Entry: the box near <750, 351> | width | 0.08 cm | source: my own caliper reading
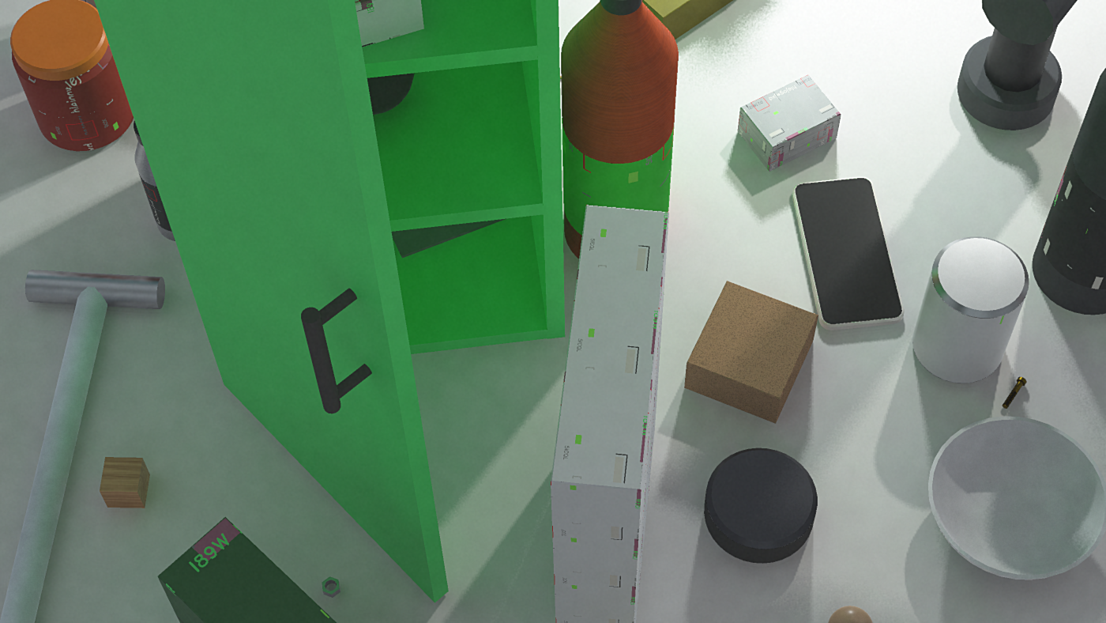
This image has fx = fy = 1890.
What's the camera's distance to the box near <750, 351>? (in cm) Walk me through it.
0.08 cm can't be right, so I'll go by the picture.
Actual size ≈ 8.3 cm
Endpoints: (702, 332), (799, 370)
Size in the image = √((799 − 702)² + (370 − 332)²) = 104 px
Depth = focal length × actual size ÷ size in the image = 1890 × 8.3 ÷ 104 = 150.8 cm
